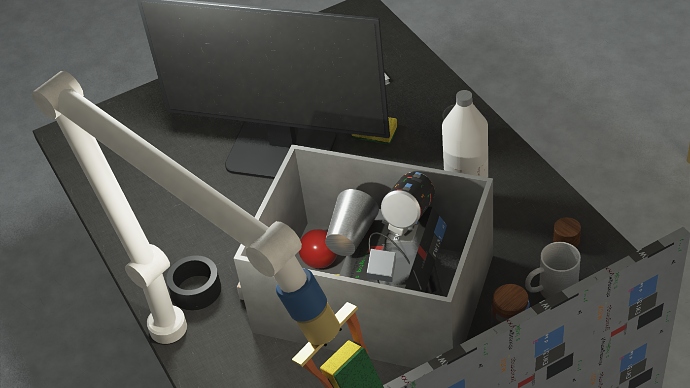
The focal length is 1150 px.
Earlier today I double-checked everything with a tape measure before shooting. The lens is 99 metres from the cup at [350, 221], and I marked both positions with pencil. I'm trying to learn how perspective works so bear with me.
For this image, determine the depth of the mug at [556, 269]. 2.23 metres
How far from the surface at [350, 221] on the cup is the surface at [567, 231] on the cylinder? 0.45 metres
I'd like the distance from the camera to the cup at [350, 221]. I think there's been a mix-up: it looks like 2.13 metres, not 99 metres.
